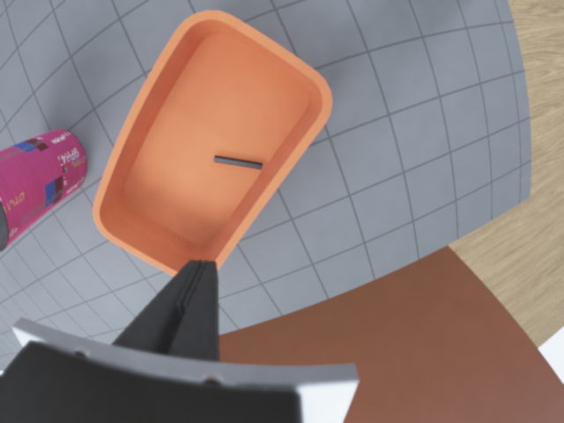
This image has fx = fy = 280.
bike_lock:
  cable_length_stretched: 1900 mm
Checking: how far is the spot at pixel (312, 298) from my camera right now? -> about 311 mm
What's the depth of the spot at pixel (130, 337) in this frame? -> about 61 mm
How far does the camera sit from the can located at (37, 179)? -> about 145 mm
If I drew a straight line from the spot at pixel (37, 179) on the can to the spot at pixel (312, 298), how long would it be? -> about 298 mm
